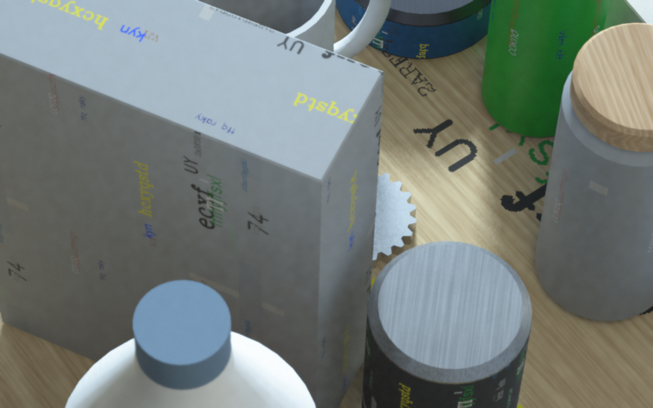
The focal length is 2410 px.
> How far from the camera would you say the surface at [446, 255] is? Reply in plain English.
97.3 centimetres or so.
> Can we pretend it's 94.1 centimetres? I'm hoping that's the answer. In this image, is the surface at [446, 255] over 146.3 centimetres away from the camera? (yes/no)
no
